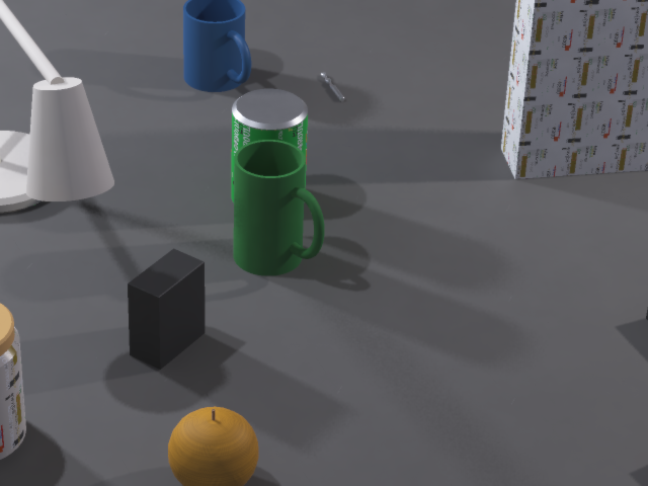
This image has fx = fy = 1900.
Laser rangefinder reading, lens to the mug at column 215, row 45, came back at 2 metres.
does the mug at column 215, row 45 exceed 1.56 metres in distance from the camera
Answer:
Yes.
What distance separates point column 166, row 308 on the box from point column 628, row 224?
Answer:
0.5 metres
